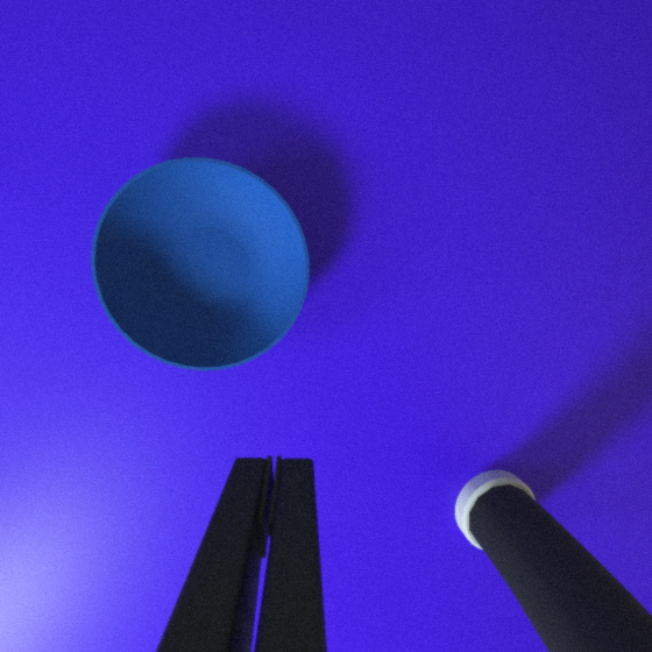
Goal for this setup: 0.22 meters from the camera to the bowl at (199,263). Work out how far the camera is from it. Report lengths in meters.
About 0.377 meters from the camera.

